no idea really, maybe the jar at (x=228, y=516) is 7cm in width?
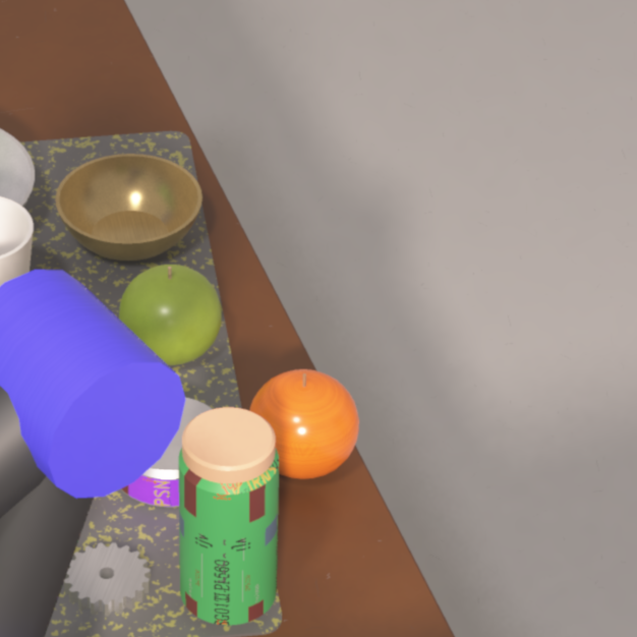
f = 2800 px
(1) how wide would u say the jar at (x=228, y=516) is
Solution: 6cm, roughly.
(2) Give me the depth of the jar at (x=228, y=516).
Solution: About 179cm from the camera.
